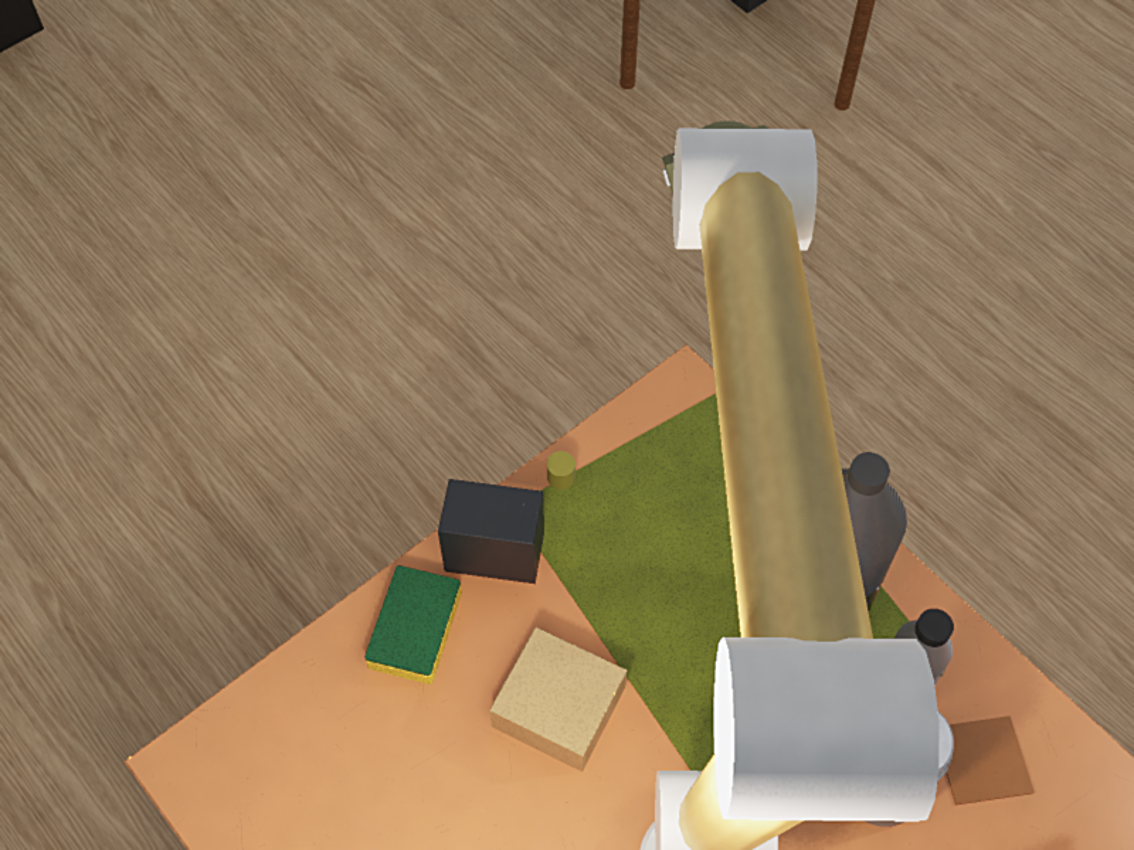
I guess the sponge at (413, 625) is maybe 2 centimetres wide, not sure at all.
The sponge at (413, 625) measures 7 centimetres across.
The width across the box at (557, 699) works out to 10 centimetres.
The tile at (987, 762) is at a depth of 131 centimetres.
